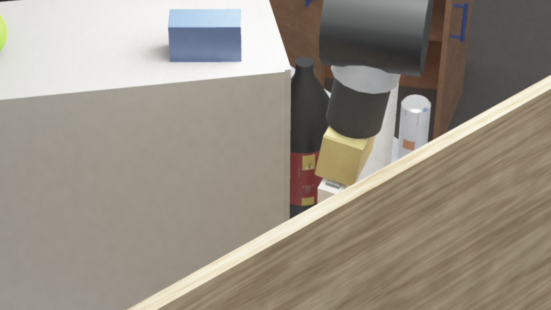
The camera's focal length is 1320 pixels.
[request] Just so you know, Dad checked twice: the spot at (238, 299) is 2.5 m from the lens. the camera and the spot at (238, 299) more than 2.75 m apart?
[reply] no
